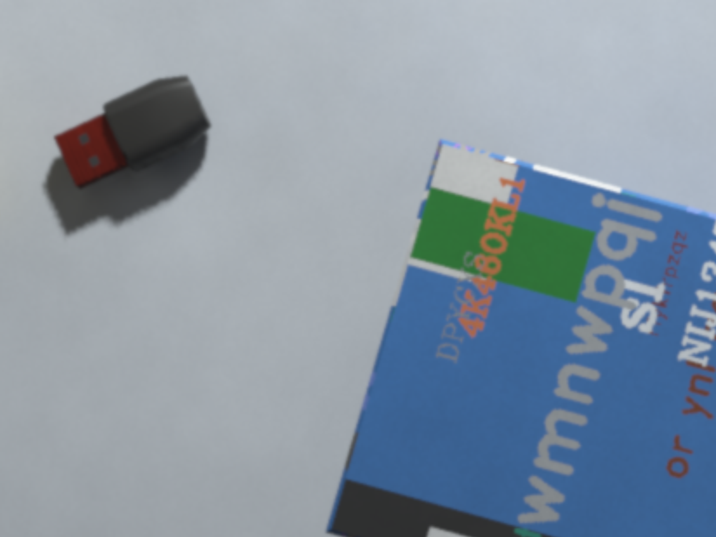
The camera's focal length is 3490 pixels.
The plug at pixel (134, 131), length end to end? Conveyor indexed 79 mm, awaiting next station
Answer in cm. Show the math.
Distance ≈ 73.3 cm
Edges: (66, 162), (199, 101)
Span in pixels = √((199 - 66)² + (162 - 101)²) = 146 px
Real span = distance · span in pixels / focal length = 73.3 · 146 / 3490 = 3.1 cm
